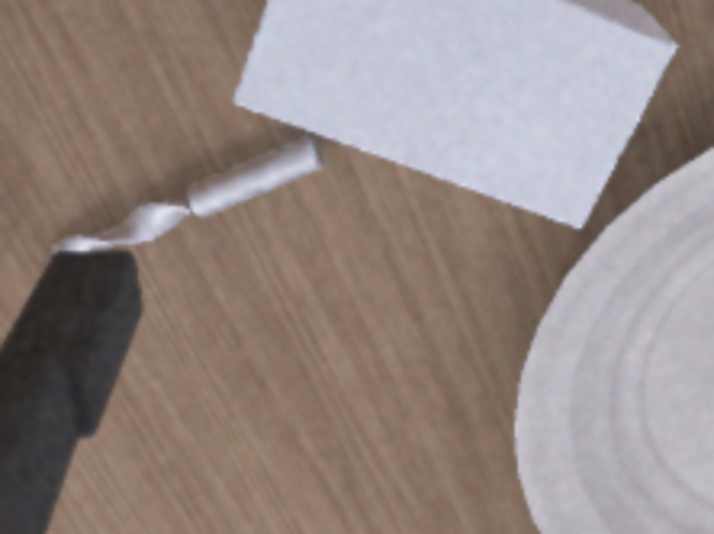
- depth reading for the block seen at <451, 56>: 21 cm
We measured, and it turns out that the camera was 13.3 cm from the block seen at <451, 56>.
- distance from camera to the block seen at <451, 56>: 13.3 cm
